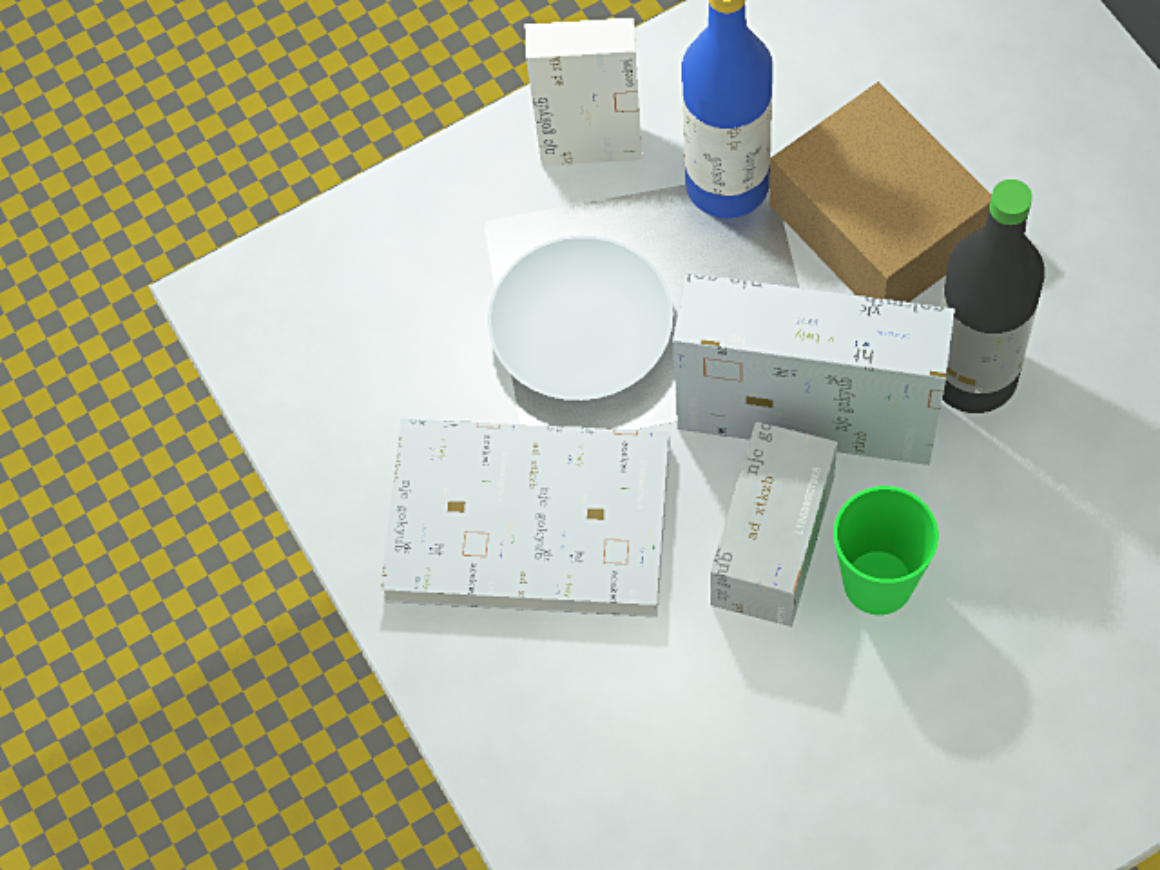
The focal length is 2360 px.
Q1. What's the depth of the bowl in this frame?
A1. 6.8 ft

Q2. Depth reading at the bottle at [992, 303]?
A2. 6 ft

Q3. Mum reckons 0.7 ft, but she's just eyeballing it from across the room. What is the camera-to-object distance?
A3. 6 ft

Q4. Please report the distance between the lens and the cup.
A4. 6.4 ft

